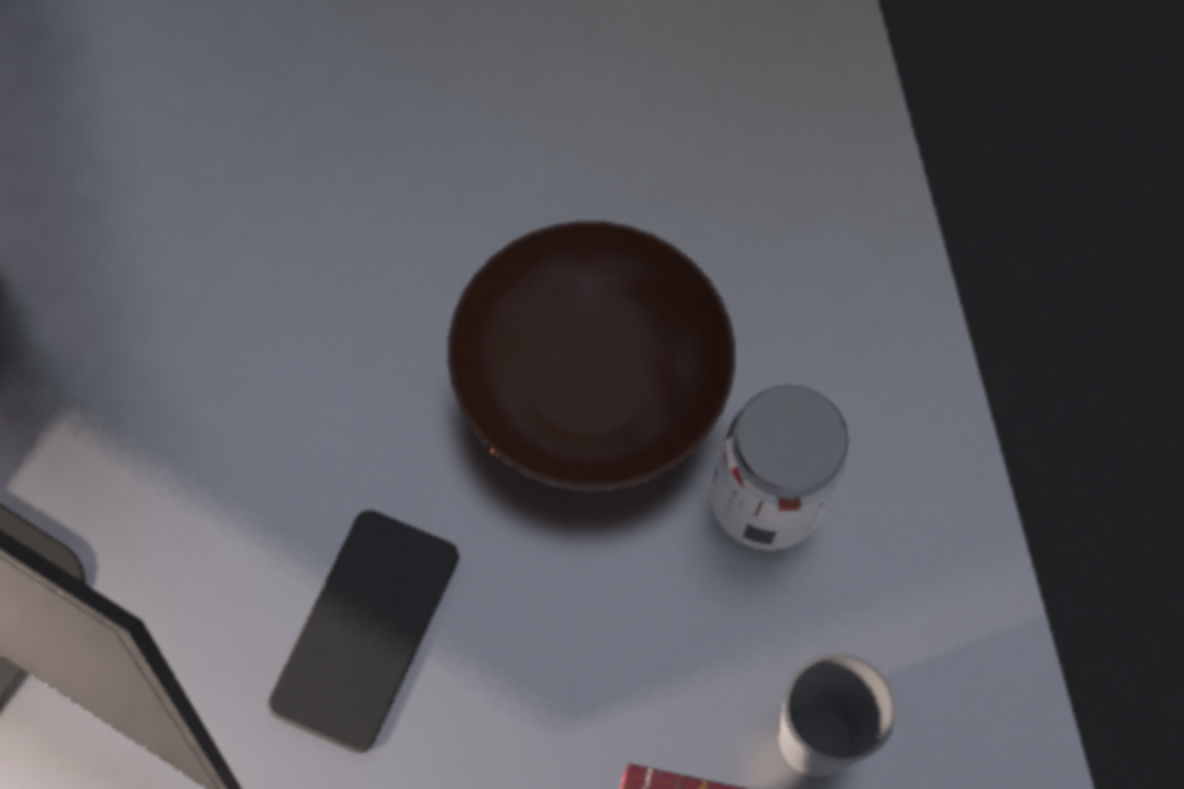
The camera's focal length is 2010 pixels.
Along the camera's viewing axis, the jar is 118.1 cm out.
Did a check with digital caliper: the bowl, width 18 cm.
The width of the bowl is 18 cm.
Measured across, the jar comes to 7.1 cm.
